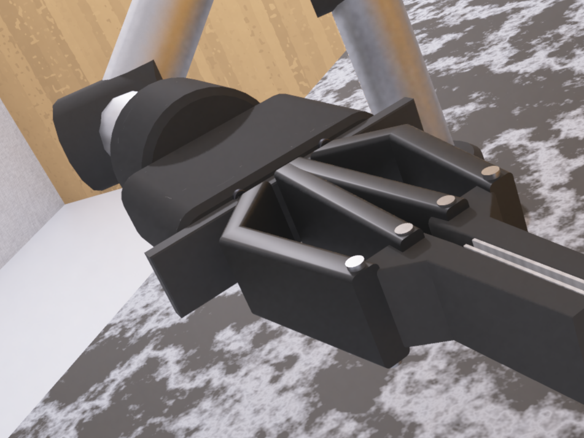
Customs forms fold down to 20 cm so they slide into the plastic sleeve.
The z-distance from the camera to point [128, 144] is 31.6 cm.
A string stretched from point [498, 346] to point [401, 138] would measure 8.4 cm.
